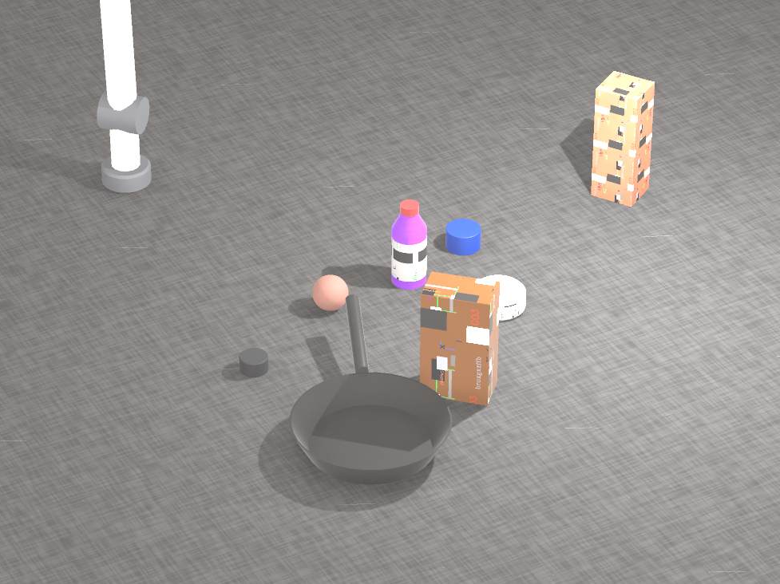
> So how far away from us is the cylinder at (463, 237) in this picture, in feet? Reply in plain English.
Relative to the camera, the cylinder at (463, 237) sits at a depth of 16.7 feet.
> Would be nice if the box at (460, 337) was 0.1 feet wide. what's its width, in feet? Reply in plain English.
In reality, the box at (460, 337) is 0.4 feet wide.
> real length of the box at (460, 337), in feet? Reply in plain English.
The span of the box at (460, 337) along its longest direction is 0.6 feet.
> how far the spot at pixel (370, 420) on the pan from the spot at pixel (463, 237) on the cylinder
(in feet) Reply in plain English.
The Euclidean distance from the spot at pixel (370, 420) on the pan to the spot at pixel (463, 237) on the cylinder measures 1.6 feet.
